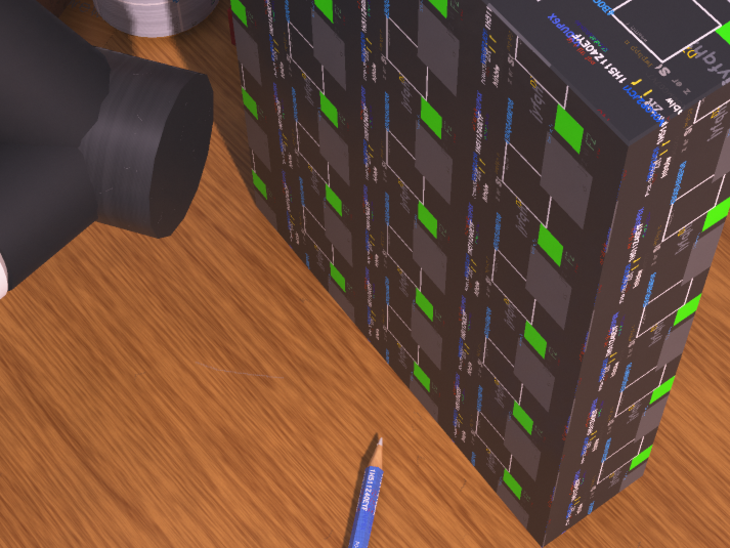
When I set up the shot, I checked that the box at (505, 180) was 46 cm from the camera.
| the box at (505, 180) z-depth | 46 cm |
